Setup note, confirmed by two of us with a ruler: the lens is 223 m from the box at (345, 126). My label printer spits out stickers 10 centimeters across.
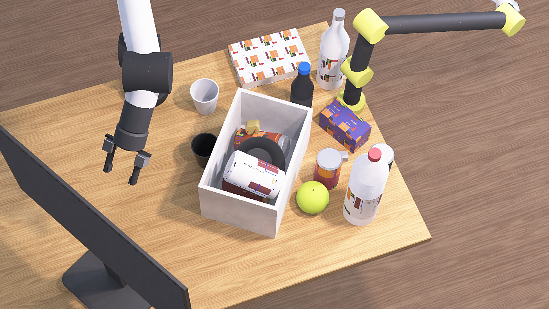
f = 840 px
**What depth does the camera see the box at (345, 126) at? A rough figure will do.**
About 223 centimeters, going by the photo. Is 223 m a typo?

